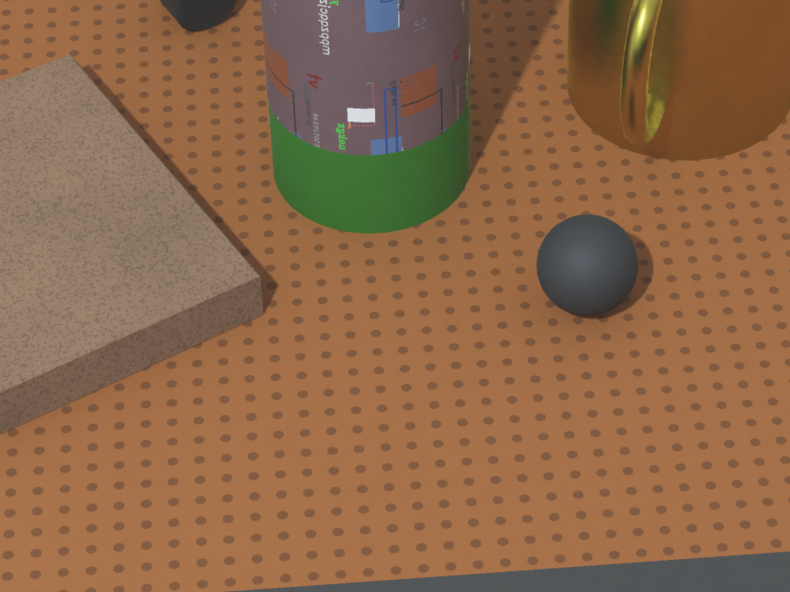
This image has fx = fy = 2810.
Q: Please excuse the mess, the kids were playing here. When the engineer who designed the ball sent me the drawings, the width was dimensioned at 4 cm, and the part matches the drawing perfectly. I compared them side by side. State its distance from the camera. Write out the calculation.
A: Real size ≈ 4.0 cm (as stated)
Edge pixels: (536, 265), (637, 265)
Size in pixels = 637 - 536 = 101 px
Depth = focal length * real size / size in pixels = 2810 * 4.0 / 101 = 111.3 cm
